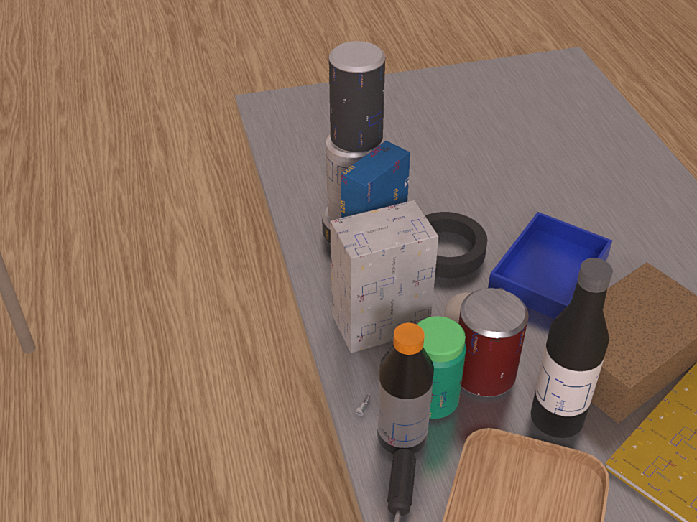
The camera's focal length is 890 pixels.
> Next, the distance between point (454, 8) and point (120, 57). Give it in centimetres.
115.2 cm
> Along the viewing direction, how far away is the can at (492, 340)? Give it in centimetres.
94.8 cm
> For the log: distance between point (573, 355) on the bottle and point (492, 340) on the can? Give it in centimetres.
9.5 cm
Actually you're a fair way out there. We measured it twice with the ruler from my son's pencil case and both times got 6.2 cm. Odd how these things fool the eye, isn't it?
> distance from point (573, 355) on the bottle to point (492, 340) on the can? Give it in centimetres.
6.2 cm
